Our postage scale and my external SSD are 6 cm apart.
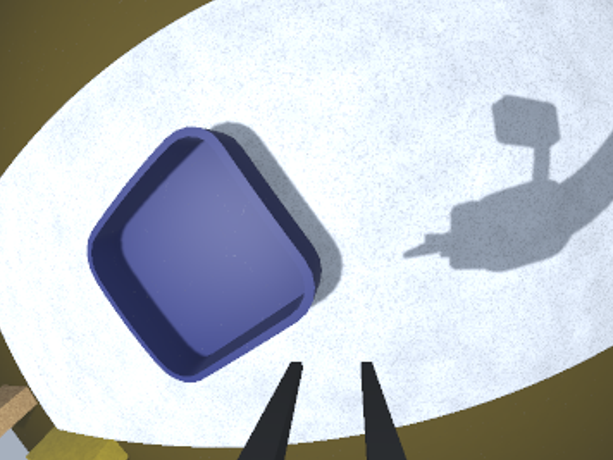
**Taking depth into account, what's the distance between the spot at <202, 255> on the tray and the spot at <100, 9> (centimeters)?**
138 cm

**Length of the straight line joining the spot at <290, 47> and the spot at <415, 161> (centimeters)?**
15 cm

